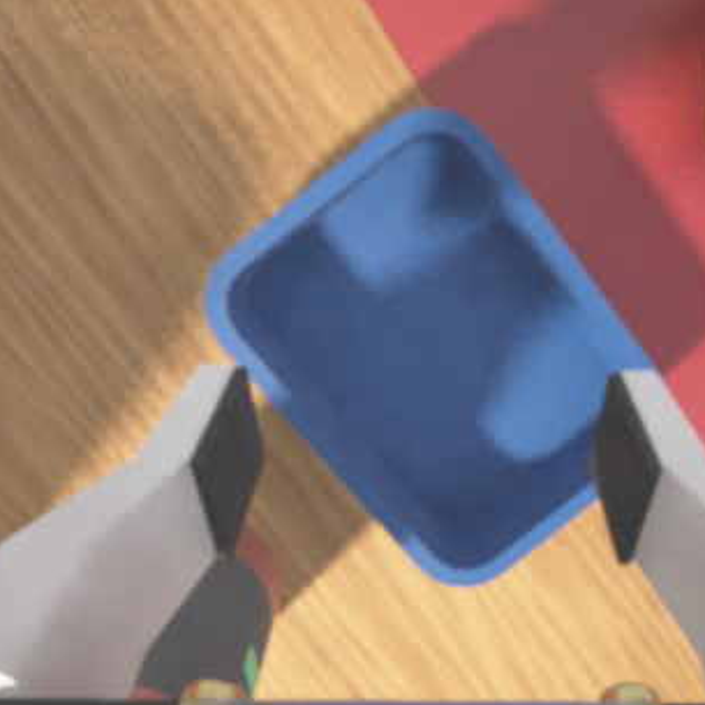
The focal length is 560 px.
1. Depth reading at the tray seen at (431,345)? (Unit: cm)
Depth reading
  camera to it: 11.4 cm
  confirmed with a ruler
The camera is 11.4 cm from the tray seen at (431,345).
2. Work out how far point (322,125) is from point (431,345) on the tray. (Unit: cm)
I get 4.8 cm.
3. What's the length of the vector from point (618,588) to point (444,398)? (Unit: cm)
I get 6.2 cm.
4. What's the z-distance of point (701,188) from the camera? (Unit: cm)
Depth: 10.6 cm.
